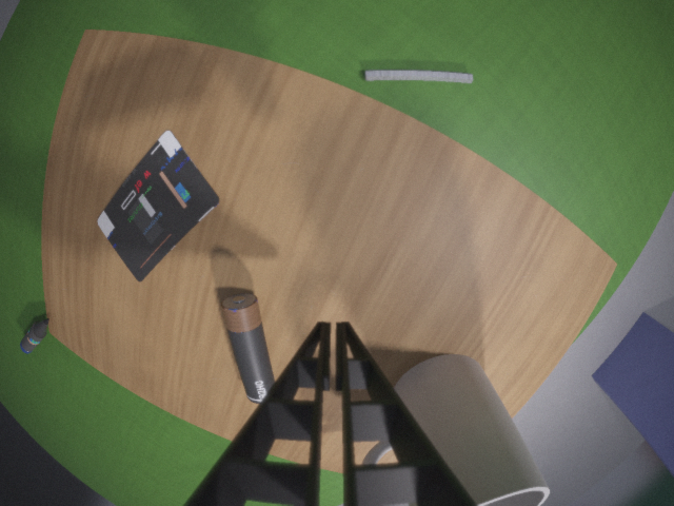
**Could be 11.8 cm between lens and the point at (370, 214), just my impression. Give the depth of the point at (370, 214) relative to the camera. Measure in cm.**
The camera is 14.9cm from the point at (370, 214).

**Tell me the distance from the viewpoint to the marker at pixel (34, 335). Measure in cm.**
It's about 16.7cm away.

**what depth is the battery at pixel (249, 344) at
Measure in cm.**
About 15.1cm.

